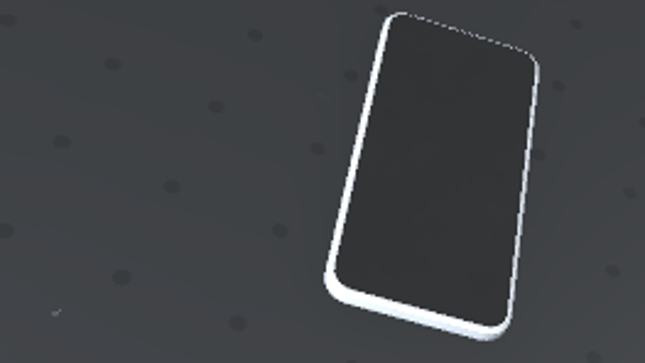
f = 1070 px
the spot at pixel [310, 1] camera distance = 18.3 inches.
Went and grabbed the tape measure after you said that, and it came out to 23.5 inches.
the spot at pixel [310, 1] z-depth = 23.5 inches.
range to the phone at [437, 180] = 20.9 inches.
